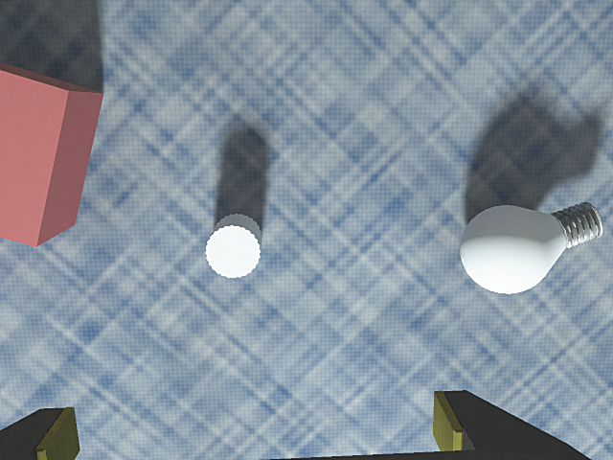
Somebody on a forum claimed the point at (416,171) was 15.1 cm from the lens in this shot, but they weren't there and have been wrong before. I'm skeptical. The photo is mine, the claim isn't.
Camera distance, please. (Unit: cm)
Approximately 19.8 cm.
